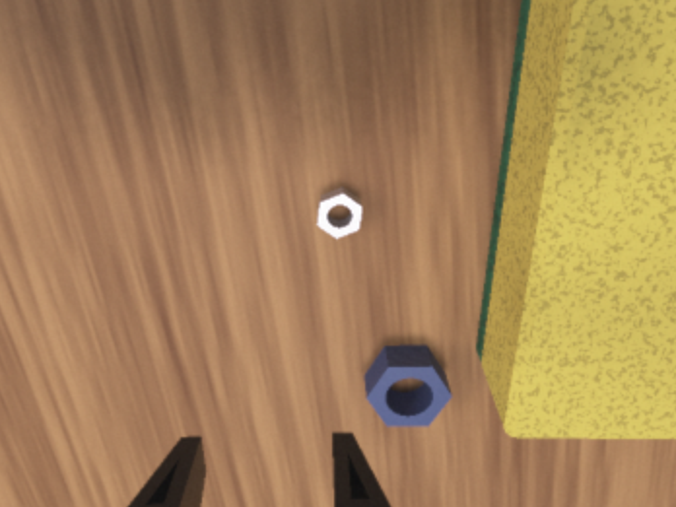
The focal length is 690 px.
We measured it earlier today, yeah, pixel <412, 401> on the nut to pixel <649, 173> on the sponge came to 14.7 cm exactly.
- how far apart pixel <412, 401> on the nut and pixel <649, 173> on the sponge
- 14.7 cm.
